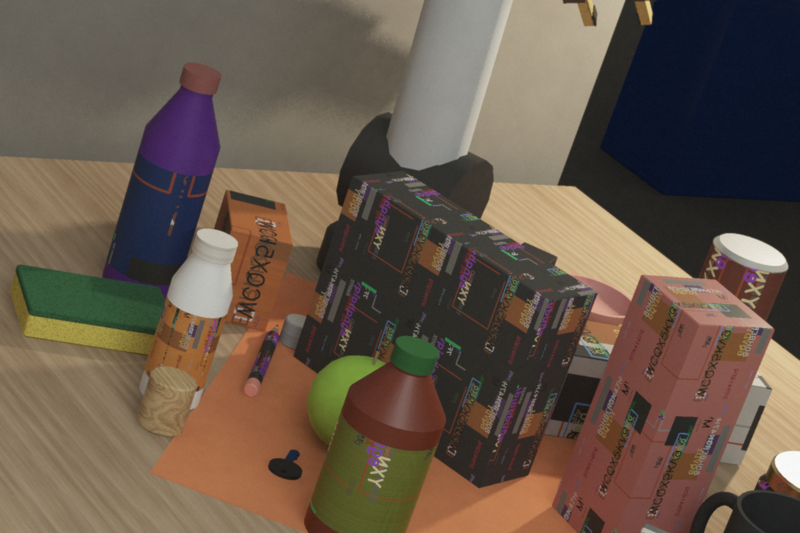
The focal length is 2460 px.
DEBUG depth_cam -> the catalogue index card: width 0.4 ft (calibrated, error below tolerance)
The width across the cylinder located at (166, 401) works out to 0.1 ft.
